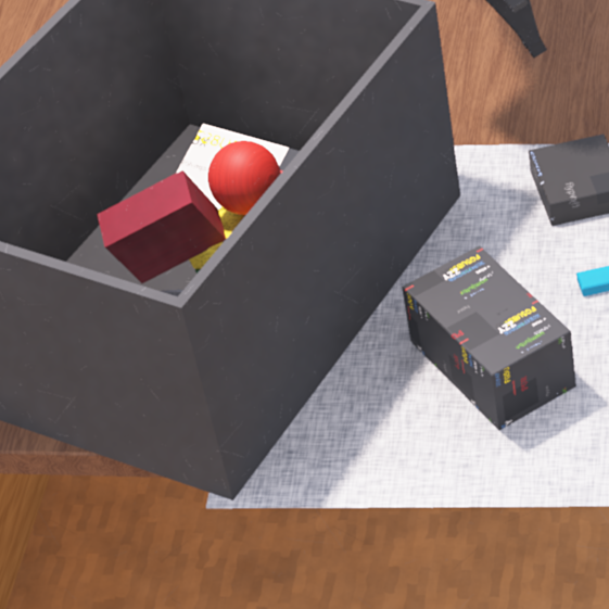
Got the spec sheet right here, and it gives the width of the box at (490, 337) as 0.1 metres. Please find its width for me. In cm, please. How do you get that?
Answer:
Real span = 10.0 cm (given)
There's nothing to calculate: the width is 10.0 cm.
